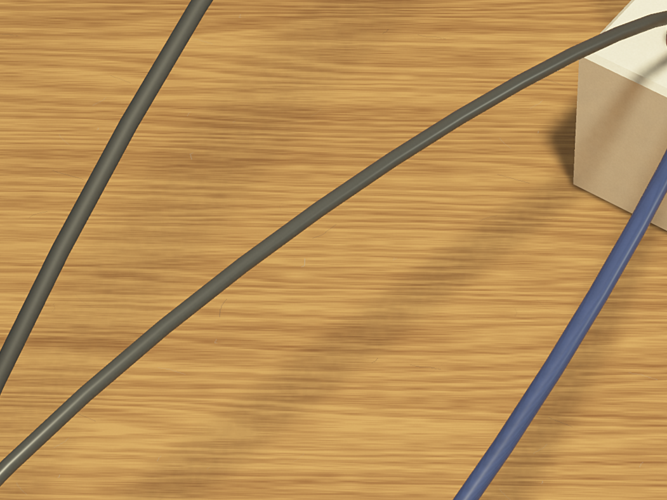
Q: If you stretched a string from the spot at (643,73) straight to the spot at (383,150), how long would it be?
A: About 11.8 centimetres.
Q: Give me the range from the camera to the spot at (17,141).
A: About 120.7 centimetres.
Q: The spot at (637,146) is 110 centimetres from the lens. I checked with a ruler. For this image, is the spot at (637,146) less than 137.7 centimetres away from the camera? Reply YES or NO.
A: YES.
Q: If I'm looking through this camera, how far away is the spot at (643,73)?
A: About 107.9 centimetres.
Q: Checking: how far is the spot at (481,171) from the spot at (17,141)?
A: About 16.4 centimetres.
